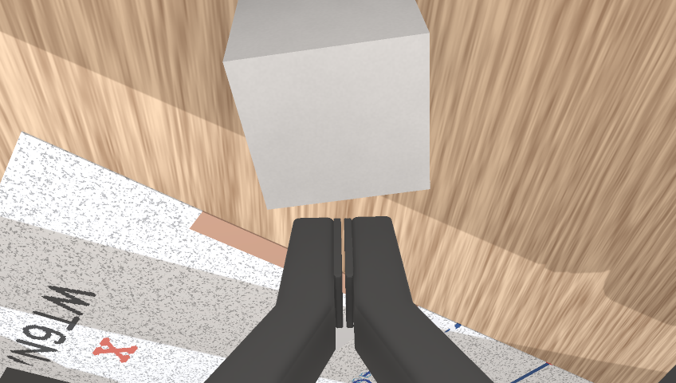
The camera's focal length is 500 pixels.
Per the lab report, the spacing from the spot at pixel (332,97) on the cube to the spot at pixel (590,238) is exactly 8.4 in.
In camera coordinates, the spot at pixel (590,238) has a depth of 11.6 in.
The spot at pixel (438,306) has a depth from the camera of 13.1 in.
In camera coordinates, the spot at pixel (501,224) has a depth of 11.2 in.
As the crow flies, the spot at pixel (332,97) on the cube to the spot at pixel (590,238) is 8.4 in.
